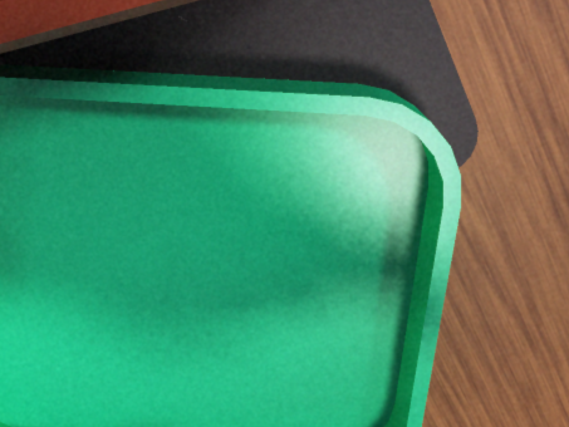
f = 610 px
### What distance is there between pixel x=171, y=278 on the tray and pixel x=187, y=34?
6.9 centimeters

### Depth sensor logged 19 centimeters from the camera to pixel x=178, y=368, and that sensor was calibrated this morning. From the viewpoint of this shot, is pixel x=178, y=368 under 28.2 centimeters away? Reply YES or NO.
YES

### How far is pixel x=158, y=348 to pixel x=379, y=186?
8.4 centimeters

